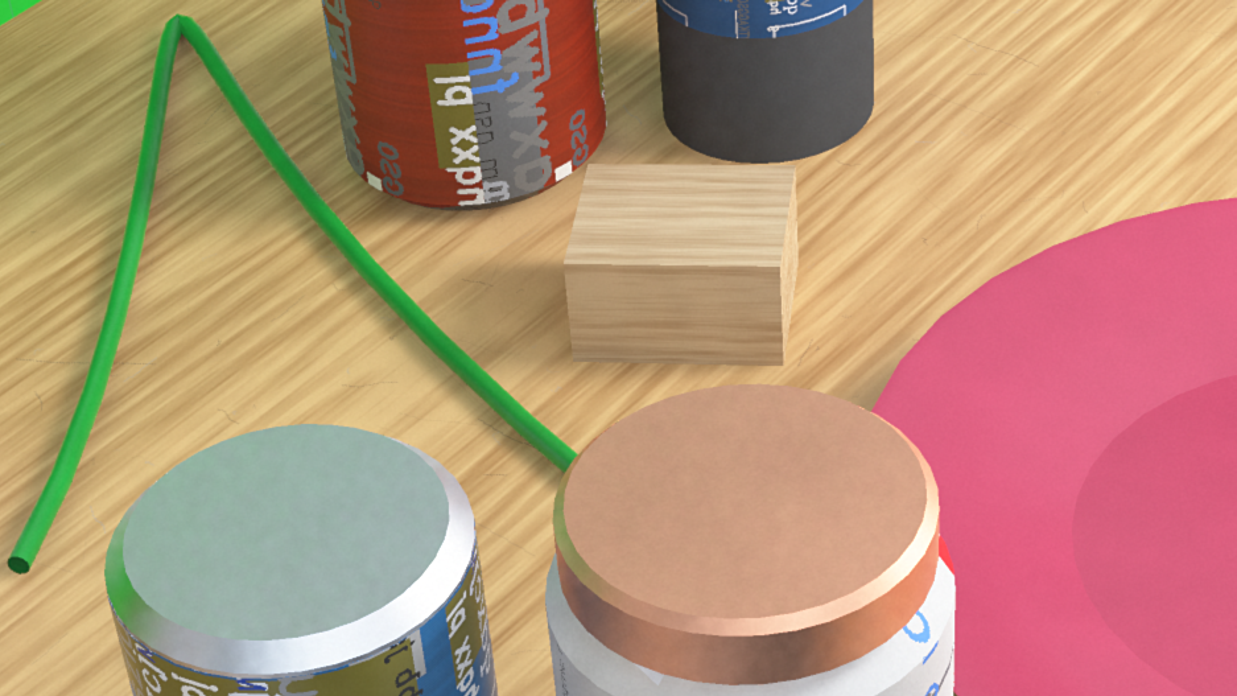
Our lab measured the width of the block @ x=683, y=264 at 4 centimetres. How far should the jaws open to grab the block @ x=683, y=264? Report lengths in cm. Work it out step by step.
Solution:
Real size = 4.0 cm, as given
There's nothing to calculate: the width is 4.0 cm.
